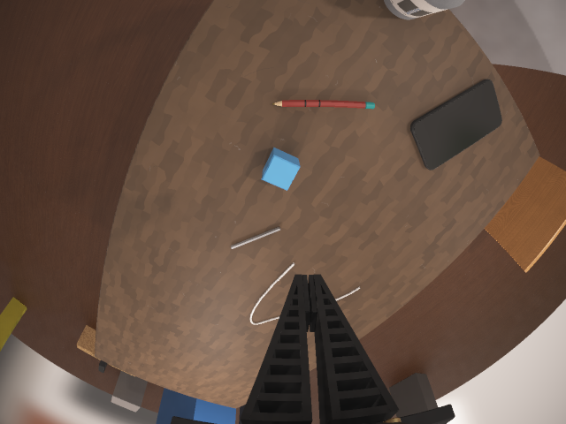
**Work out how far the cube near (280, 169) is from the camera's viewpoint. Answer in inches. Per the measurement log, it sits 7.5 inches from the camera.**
7.5

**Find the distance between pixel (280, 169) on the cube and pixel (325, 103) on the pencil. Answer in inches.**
2.4

